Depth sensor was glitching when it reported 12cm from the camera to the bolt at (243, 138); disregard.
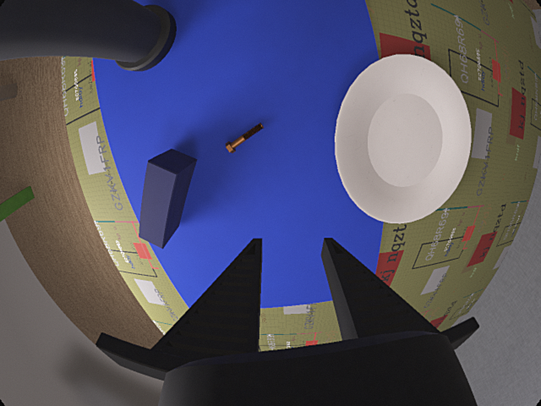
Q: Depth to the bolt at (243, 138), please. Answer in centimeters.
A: 22cm.
